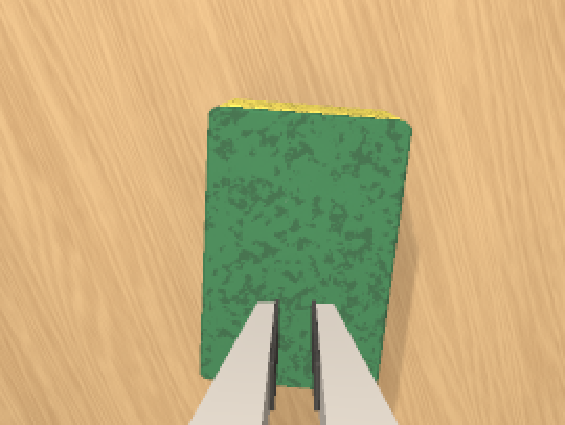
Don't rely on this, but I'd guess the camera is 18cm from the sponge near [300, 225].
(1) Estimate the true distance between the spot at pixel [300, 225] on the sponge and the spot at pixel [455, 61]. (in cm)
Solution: 8.9 centimetres
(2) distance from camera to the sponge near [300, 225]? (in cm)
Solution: 14.6 centimetres
